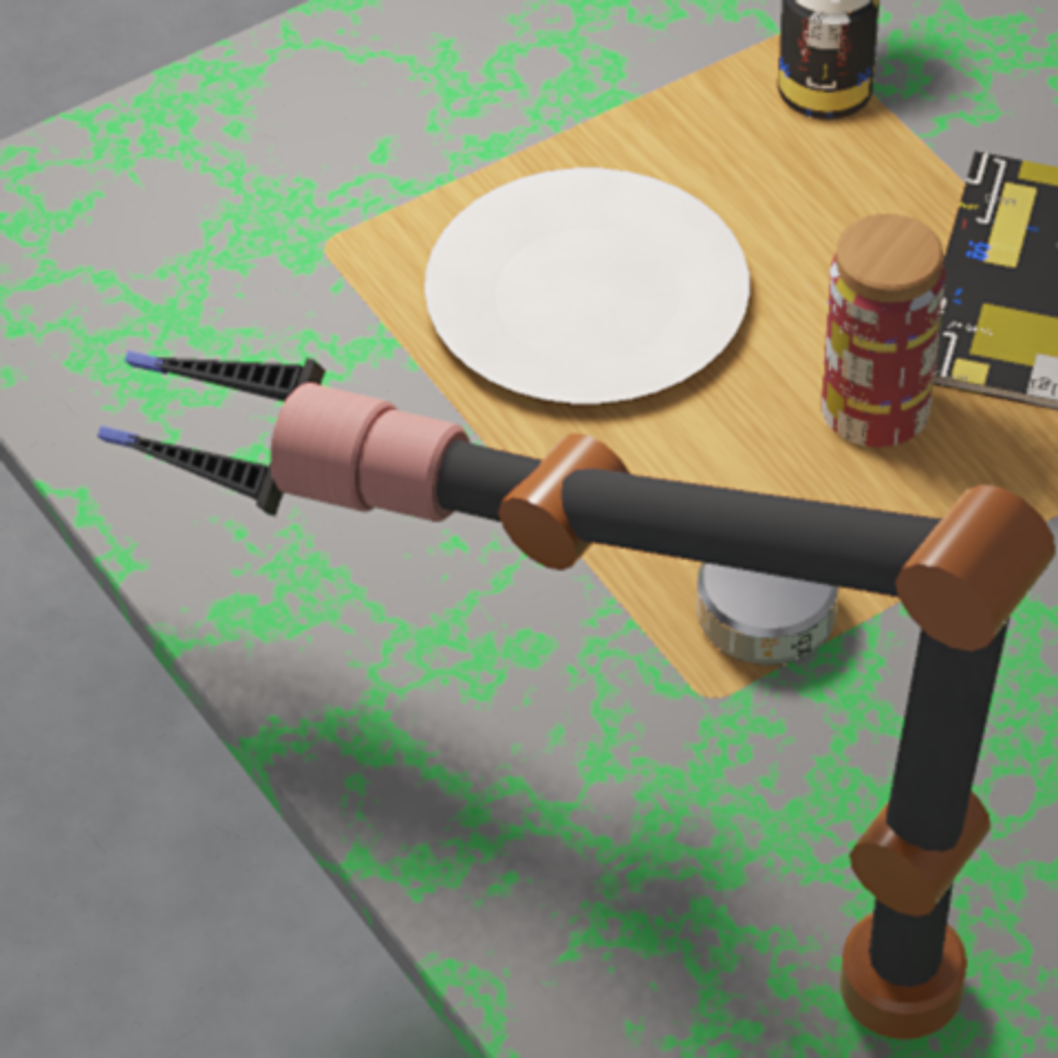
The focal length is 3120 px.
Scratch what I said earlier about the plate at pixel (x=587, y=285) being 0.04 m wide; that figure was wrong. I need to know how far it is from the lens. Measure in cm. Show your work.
Actual size ≈ 21.0 cm
Edges: (426, 285), (748, 285)
Size in pixels = 748 - 426 = 322 px
Distance from the camera = focal length · actual size / size in pixels = 3120 · 21.0 / 322 = 203.5 cm
